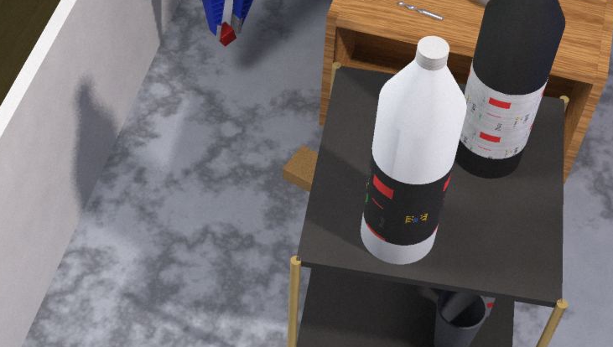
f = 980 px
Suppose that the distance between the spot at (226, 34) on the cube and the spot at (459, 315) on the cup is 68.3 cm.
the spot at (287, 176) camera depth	186.1 cm
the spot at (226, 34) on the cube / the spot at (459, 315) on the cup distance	68.3 cm
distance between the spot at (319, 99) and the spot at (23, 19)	198.7 cm
